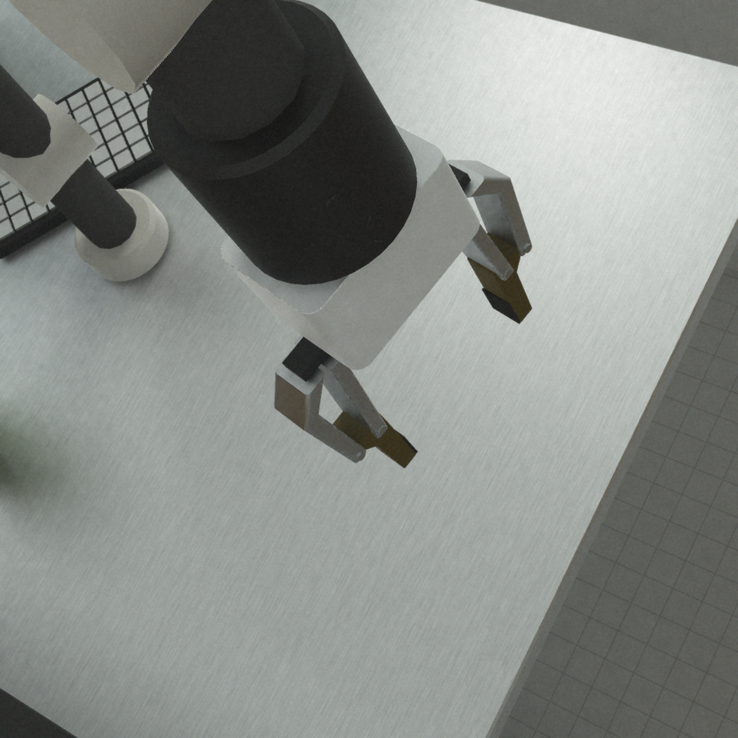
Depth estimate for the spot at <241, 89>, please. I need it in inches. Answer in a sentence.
The depth of the spot at <241, 89> is 14.9 in.

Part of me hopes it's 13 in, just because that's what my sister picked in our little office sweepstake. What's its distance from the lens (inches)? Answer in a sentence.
The z-distance from the camera to the spot at <241, 89> is 14.9 in.

